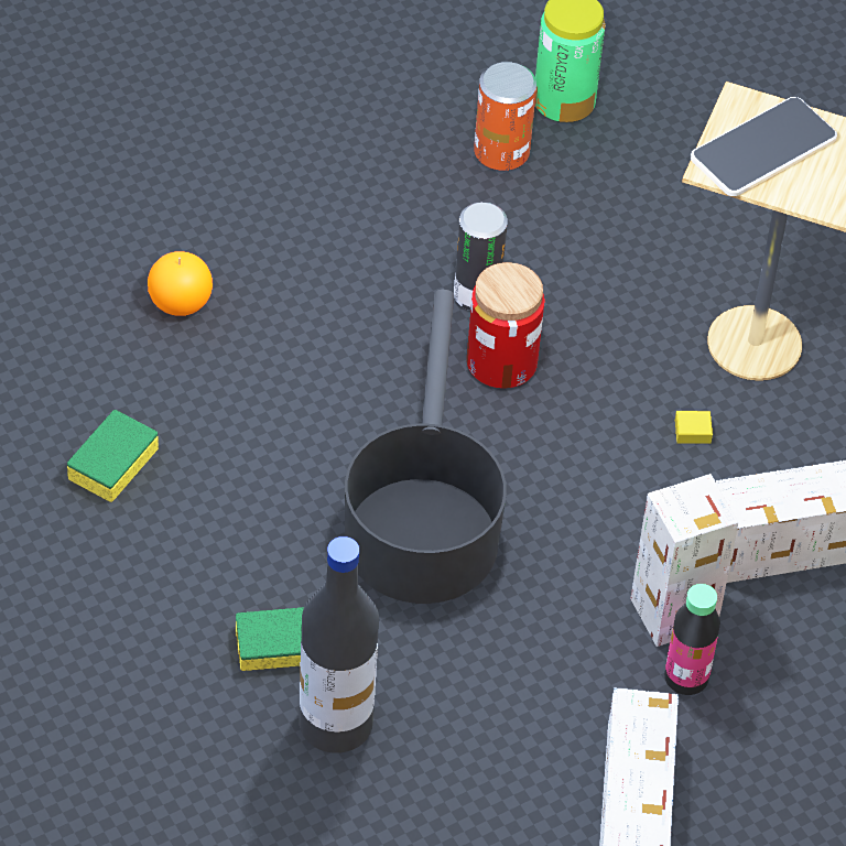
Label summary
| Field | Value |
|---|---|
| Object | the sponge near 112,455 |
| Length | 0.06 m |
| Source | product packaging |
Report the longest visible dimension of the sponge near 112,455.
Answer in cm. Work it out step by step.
Real size = 6.0 cm (your figure)
There's nothing to calculate: the length is 6.0 cm.
